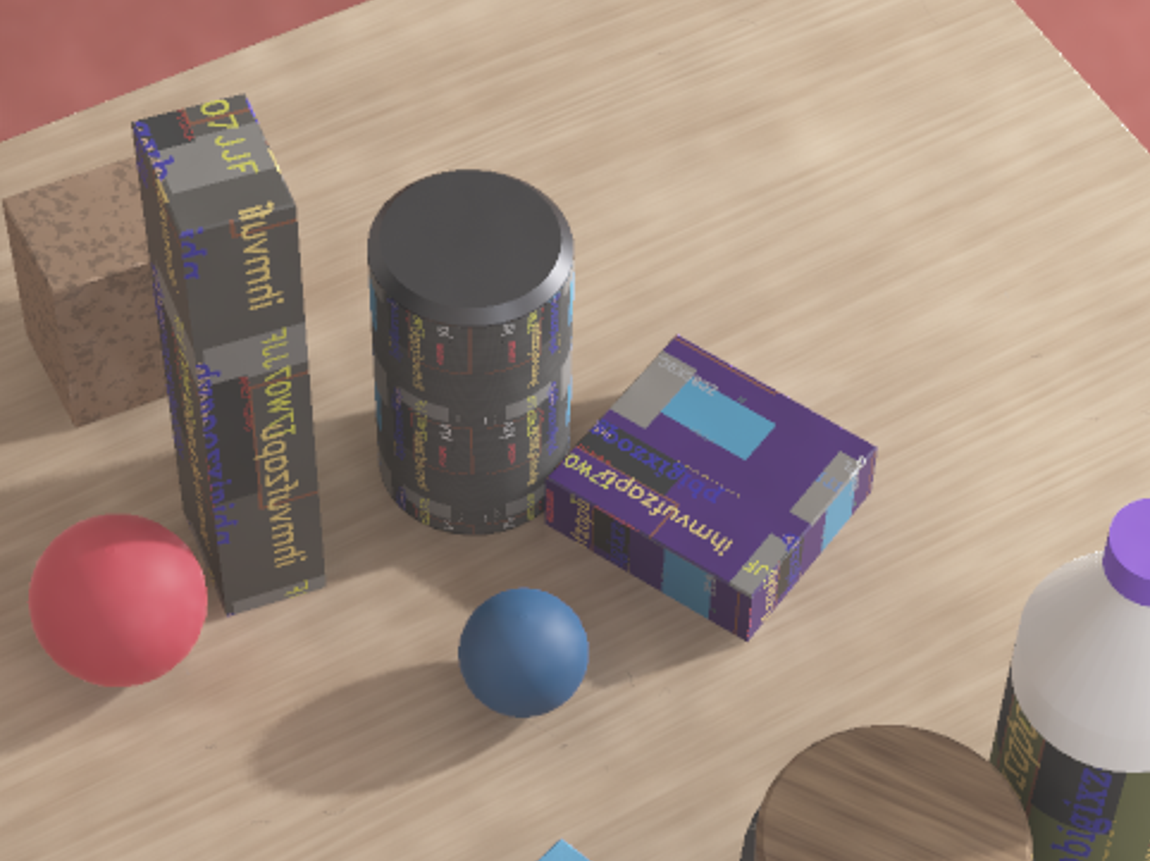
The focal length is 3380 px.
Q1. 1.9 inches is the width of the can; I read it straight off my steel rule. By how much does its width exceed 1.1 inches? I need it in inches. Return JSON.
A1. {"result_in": 0.8}

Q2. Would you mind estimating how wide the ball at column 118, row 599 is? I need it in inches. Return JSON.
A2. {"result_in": 1.6}

